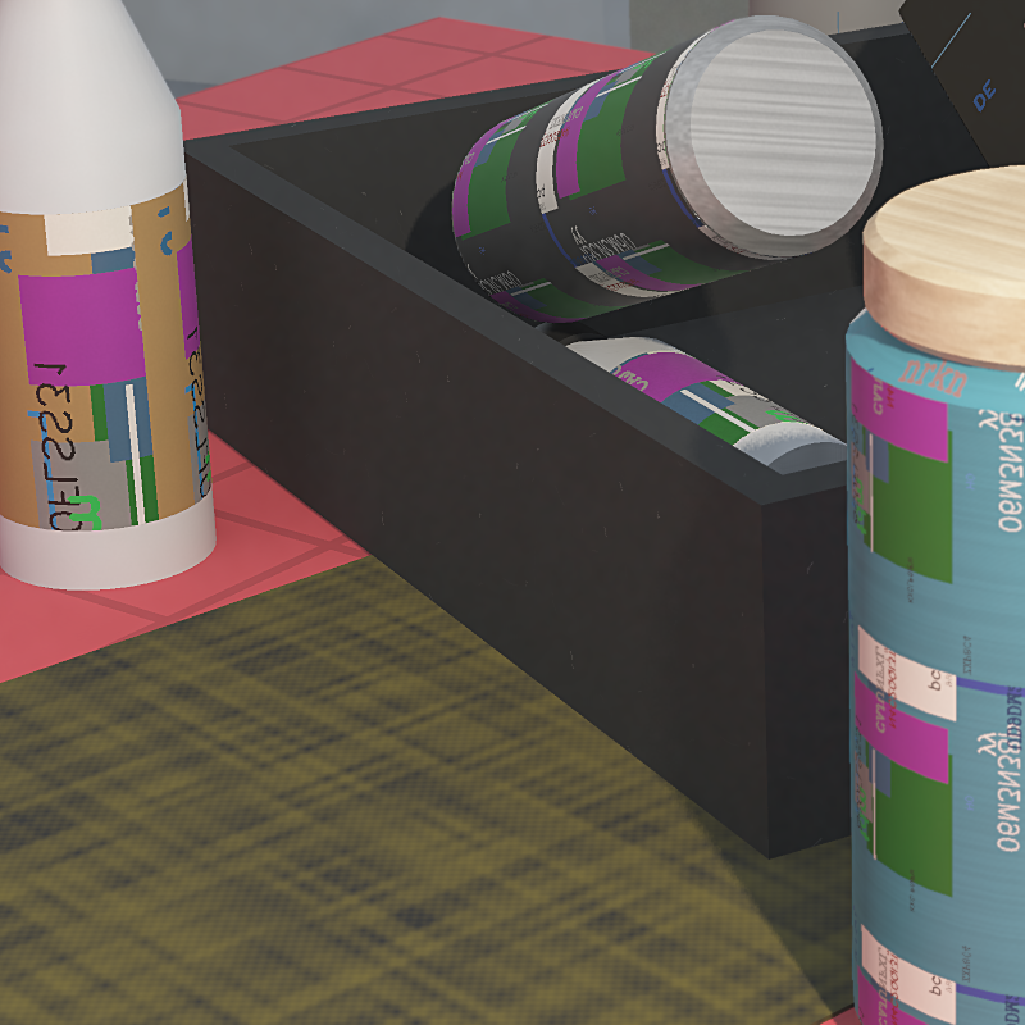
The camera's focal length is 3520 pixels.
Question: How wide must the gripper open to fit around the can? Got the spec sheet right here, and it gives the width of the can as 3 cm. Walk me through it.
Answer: Real size = 3.0 cm (your figure)
Answer: 3.0 cm
